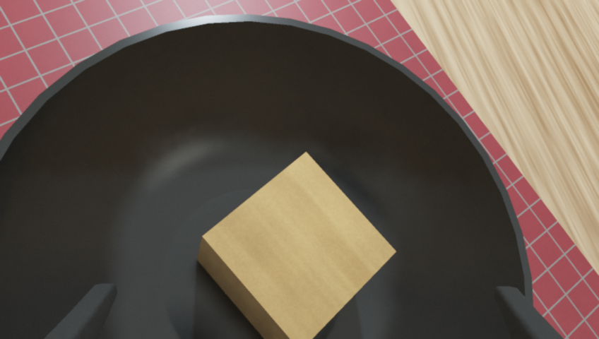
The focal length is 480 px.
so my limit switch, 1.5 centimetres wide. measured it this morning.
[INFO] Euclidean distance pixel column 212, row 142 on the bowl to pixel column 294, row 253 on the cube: 6.8 centimetres
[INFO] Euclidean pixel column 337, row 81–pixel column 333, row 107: 1.1 centimetres
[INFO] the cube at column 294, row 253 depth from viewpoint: 14.7 centimetres
